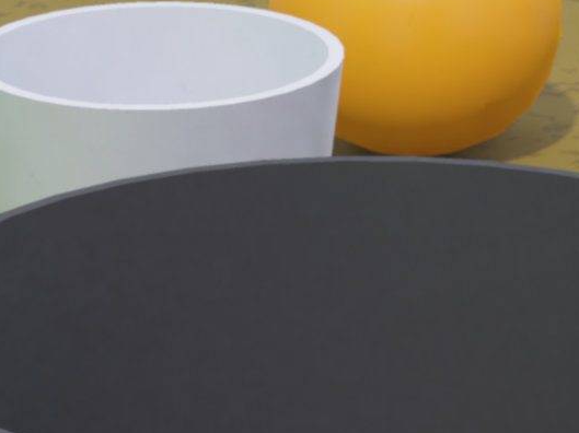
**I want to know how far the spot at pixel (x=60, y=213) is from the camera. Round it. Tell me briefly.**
The camera sees the spot at pixel (x=60, y=213) at a depth of 0.75 meters.

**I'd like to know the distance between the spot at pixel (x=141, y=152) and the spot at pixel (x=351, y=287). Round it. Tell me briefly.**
Going straight from the spot at pixel (x=141, y=152) to the spot at pixel (x=351, y=287) covers 0.06 meters.

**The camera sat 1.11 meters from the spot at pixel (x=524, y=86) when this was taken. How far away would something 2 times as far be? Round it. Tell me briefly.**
That would be 2.22 meters.

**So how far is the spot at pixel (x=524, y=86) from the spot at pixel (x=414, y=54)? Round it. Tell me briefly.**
Between the spot at pixel (x=524, y=86) and the spot at pixel (x=414, y=54), the distance is 0.04 meters.

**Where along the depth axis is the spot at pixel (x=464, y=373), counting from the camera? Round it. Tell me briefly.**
The distance from the camera to the spot at pixel (x=464, y=373) is 0.82 meters.

